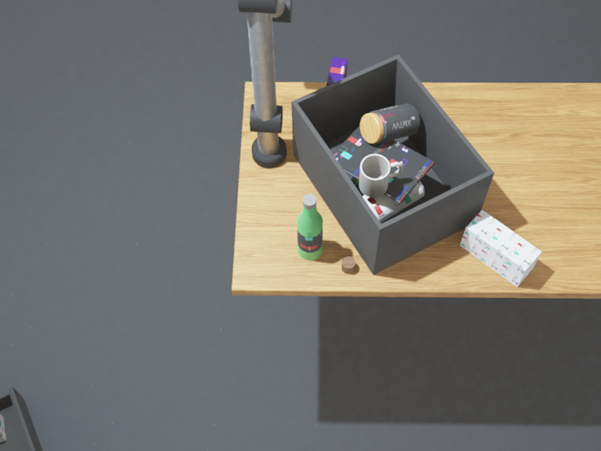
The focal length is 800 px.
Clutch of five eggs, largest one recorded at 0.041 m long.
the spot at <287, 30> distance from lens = 3.42 m
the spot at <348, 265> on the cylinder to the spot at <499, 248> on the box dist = 0.35 m
